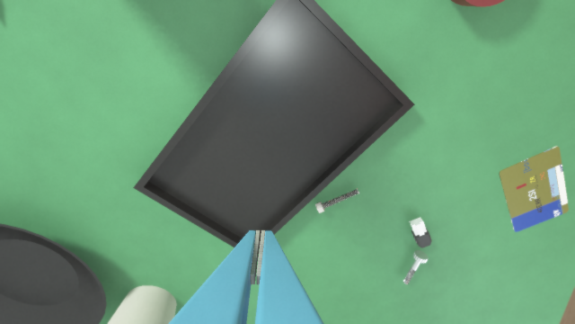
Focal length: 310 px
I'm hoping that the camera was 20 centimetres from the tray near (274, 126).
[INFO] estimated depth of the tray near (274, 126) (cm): 26
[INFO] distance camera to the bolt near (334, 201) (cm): 29
